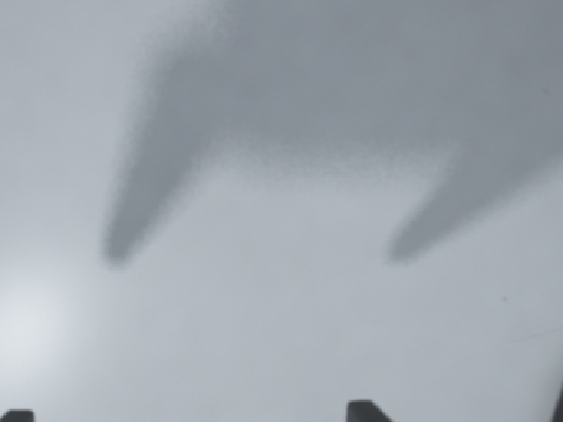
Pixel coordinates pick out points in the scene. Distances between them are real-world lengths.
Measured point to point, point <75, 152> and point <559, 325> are 13.7 centimetres apart.
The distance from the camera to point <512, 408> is 15.9 centimetres.
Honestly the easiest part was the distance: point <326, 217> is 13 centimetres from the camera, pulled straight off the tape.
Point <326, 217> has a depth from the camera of 13 centimetres.
